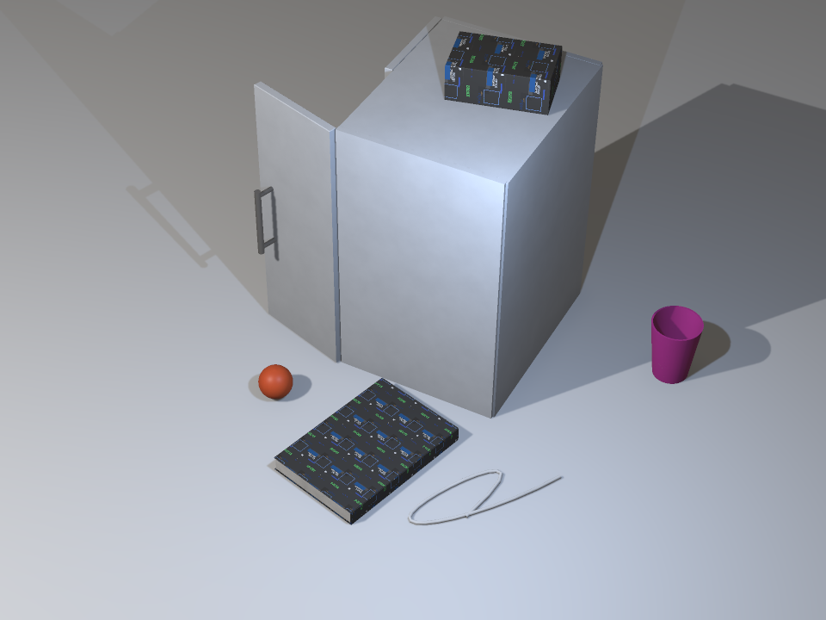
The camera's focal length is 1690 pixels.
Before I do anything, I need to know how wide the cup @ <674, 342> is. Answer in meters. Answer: 0.07 meters
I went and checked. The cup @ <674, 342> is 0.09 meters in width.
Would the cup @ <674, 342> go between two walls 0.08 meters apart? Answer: nope
